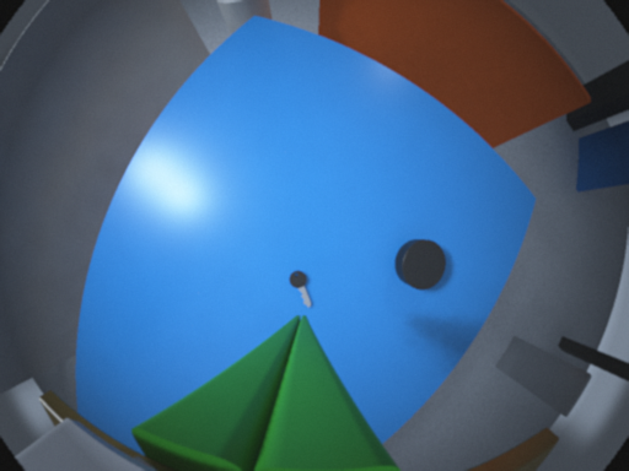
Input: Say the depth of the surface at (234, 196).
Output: 24 centimeters
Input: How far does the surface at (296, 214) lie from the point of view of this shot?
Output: 24 centimeters
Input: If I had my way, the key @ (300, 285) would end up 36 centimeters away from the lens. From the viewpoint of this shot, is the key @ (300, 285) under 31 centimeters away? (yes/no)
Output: yes
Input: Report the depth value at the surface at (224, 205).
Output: 24 centimeters
